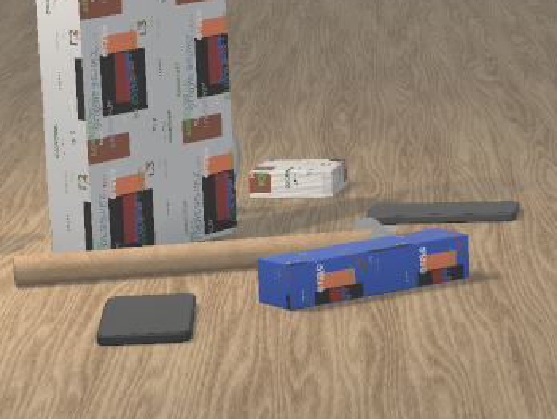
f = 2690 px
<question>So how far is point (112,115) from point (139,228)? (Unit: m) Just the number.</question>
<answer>0.1</answer>
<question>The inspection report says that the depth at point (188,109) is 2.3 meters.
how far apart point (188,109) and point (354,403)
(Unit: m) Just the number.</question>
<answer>0.6</answer>
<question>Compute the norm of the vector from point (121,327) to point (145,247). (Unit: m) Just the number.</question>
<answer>0.2</answer>
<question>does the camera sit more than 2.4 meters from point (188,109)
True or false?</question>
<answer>false</answer>
